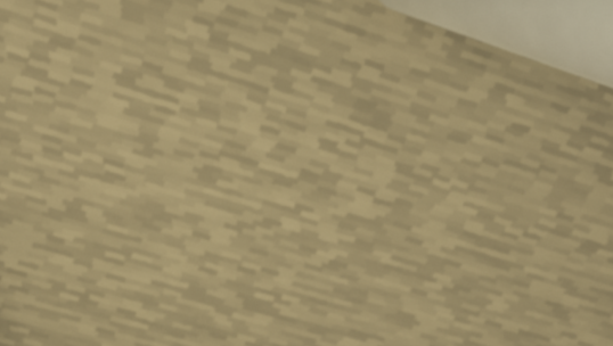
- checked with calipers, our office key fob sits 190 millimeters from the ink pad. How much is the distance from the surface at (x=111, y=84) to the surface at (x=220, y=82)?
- About 192 millimeters.
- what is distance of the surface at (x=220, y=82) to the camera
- About 1022 millimeters.
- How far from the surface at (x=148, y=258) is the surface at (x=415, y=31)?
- About 655 millimeters.
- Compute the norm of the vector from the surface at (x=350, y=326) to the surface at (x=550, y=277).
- About 417 millimeters.
